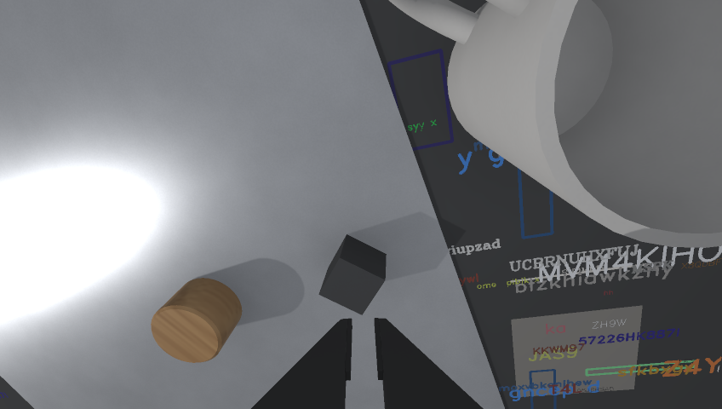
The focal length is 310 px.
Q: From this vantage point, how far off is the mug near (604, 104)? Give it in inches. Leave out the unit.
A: 4.9
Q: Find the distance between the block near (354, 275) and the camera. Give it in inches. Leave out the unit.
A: 5.8
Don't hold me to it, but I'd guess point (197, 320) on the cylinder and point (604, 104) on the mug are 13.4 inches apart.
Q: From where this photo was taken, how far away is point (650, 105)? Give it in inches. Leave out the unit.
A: 4
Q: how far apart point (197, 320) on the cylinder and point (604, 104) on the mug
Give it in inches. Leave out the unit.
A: 8.3
